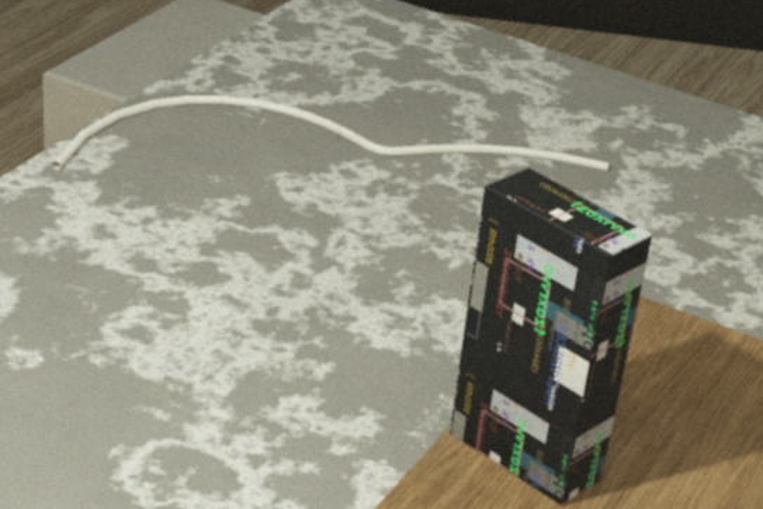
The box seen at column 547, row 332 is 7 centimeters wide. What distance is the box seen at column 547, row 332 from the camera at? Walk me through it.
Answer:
Actual span = 7.0 cm, as given
Opposite edges: (465, 320), (627, 354)
Span in pixels = √((627 - 465)² + (354 - 320)²) = 166 px
Focal length ≈ 1750 px
Depth = focal length × actual span / span in pixels = 1750 × 7.0 / 166 = 73.8 cm
